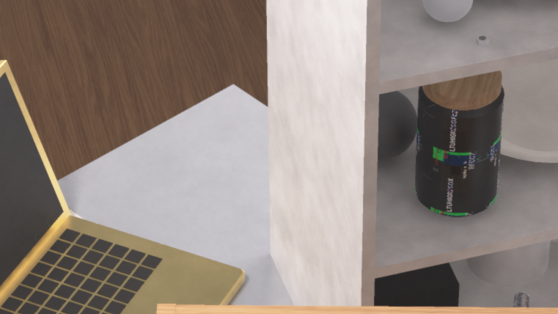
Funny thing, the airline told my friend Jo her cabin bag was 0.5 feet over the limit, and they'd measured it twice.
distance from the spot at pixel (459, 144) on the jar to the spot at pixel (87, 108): 6.6 feet
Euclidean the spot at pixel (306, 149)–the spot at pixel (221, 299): 0.8 feet
